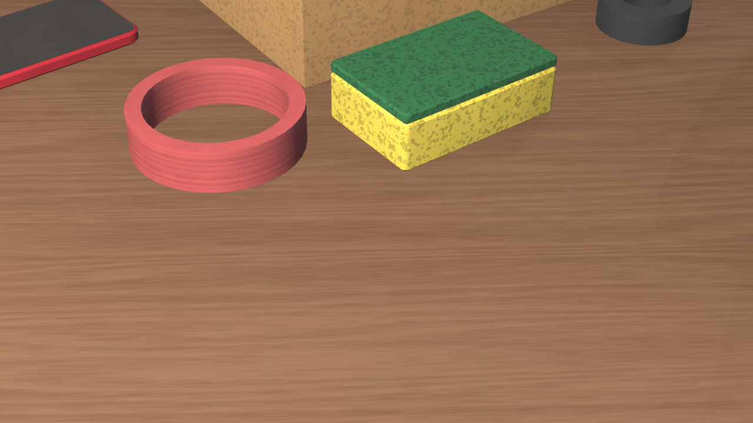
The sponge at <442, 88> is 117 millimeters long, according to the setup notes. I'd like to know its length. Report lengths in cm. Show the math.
Physical span = 11.7 cm (from the question)
No estimate is needed, so the answer is 11.7 cm.
